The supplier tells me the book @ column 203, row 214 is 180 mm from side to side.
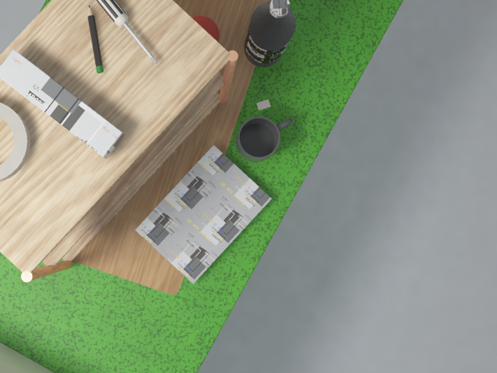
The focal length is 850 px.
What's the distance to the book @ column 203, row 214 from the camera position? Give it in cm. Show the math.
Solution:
True size ~ 18.0 cm, as given
Edge pixels: (174, 187), (232, 241)
Size in the image = sqrt((232 - 174)**2 + (241 - 187)**2) = 79 px
Distance = focal length * true size / size in the image = 850 * 18.0 / 79 = 193.7 cm
